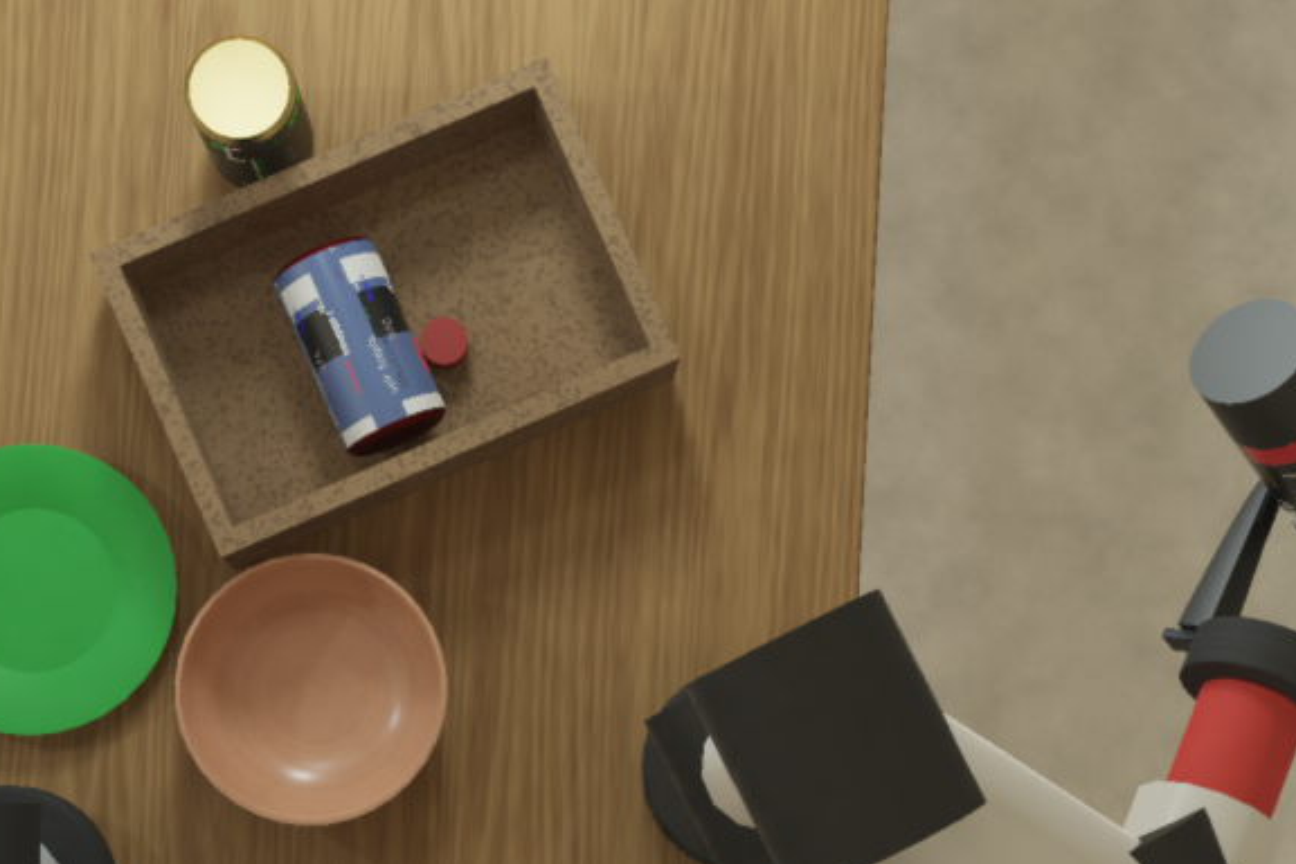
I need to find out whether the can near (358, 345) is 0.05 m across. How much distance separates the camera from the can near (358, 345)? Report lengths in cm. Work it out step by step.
Actual span ≈ 6.4 cm
Opposite edges: (312, 365), (409, 323)
Span in pixels = √((409 - 312)² + (365 - 323)²) = 106 px
Focal length ≈ 2570 px
Distance = focal length · actual span / span in pixels = 2570 · 6.4 / 106 = 155.2 cm
